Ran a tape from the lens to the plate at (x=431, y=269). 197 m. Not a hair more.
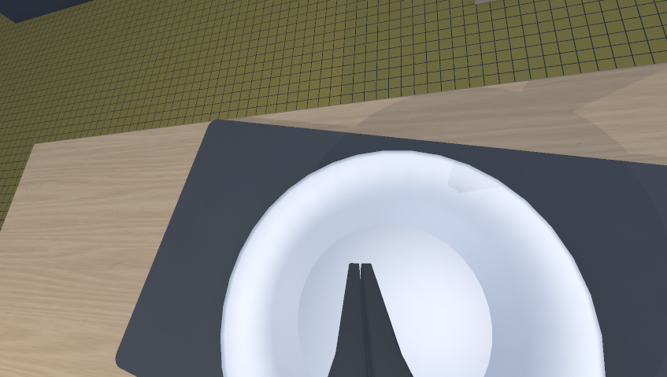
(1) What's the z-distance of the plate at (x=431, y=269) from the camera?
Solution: 197 m can't be right. It looks like about 197 millimeters.
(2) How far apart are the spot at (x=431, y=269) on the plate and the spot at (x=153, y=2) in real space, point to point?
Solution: about 2385 millimeters
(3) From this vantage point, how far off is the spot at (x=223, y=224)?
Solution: about 257 millimeters
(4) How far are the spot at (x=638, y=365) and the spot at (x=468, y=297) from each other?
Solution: about 78 millimeters
